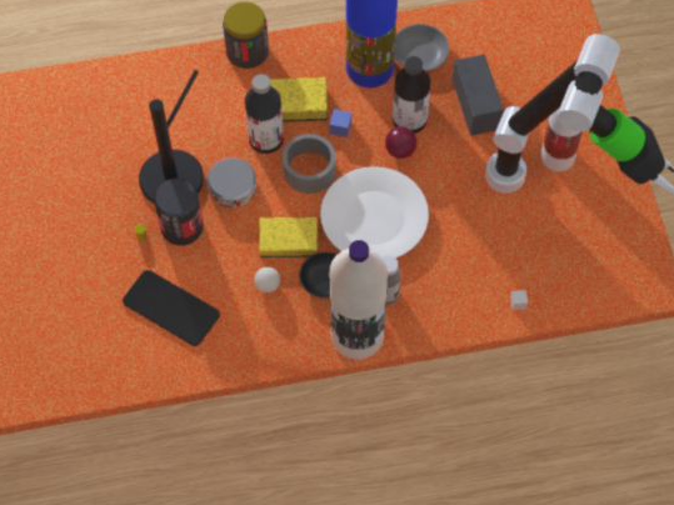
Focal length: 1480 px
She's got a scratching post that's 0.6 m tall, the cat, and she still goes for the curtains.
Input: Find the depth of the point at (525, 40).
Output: 2.73 m.
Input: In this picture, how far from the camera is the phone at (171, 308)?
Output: 2.47 m.
